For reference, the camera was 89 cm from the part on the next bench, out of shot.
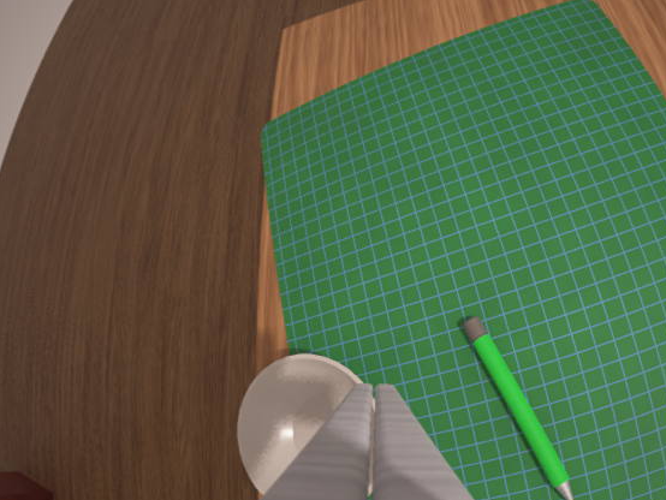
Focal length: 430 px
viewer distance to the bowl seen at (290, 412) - 30.6 cm
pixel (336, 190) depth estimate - 35 cm
